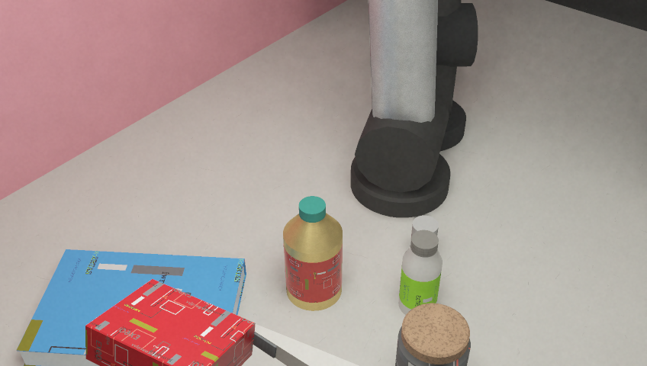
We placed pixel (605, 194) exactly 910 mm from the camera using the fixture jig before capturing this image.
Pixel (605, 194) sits 910 mm from the camera.
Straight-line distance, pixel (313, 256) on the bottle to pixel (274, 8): 590 mm.
